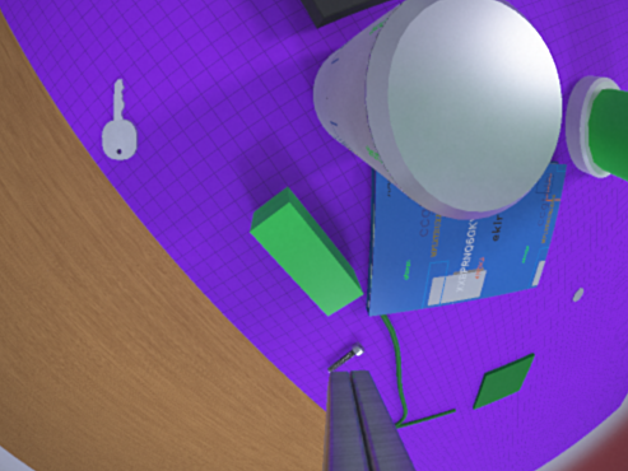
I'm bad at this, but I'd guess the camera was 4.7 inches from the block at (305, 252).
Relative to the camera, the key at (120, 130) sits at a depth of 6.4 inches.
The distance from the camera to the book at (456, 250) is 8.5 inches.
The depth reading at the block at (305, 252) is 7.2 inches.
